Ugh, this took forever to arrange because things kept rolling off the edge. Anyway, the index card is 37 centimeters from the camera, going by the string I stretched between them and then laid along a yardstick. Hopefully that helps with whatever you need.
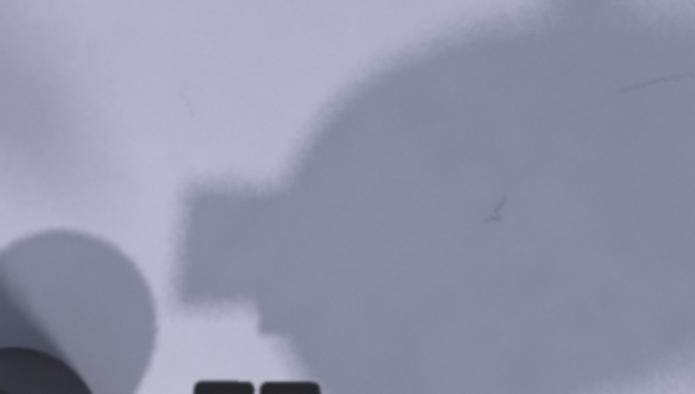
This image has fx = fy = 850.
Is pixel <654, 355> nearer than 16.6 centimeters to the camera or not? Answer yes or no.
no
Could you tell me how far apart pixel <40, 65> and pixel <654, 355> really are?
About 16.5 centimeters.
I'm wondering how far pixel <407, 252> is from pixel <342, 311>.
approx 2.1 centimeters
